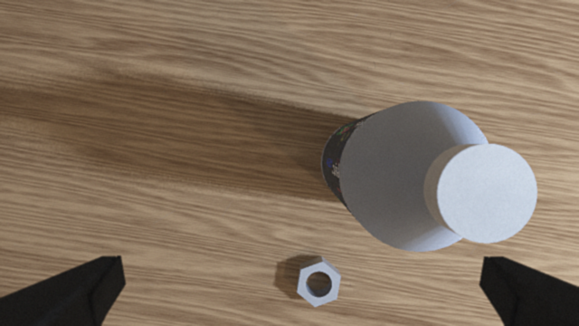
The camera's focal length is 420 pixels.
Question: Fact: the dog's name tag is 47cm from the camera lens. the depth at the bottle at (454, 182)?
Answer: 12.6cm

